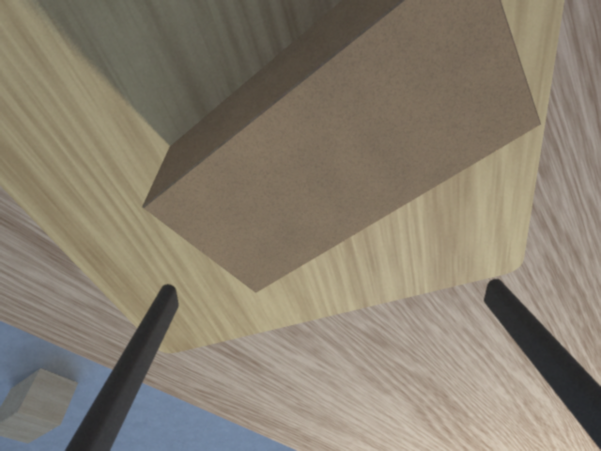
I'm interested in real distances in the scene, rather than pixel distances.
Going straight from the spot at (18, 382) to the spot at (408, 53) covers 2263 millimetres.
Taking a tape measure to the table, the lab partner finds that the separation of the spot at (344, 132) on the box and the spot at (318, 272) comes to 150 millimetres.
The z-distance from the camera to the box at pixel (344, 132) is 140 millimetres.
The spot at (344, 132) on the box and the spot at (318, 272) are 150 millimetres apart.
